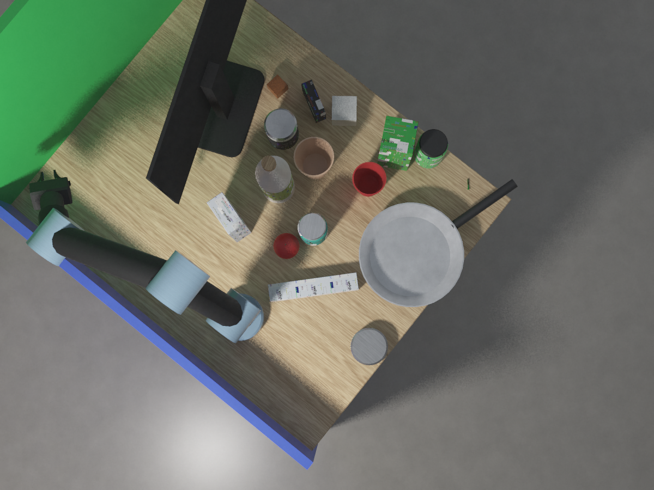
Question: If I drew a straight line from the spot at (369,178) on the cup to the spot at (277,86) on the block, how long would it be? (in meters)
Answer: Around 0.3 metres

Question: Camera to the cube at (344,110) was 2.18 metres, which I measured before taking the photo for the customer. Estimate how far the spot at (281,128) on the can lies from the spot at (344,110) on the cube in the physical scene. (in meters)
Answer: Around 0.16 metres

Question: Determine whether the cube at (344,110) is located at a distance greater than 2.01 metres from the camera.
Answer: Yes

